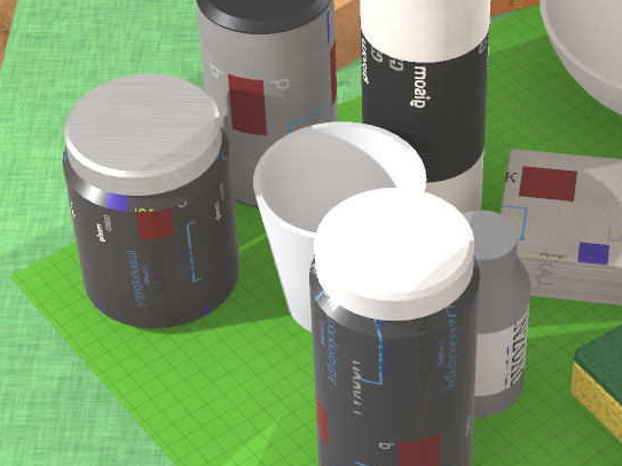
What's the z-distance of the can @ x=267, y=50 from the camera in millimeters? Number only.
839
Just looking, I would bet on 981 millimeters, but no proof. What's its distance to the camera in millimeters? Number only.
839
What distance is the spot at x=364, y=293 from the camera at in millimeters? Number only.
676
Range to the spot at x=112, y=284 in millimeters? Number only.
839
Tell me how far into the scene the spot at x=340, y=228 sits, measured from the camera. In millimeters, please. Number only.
699
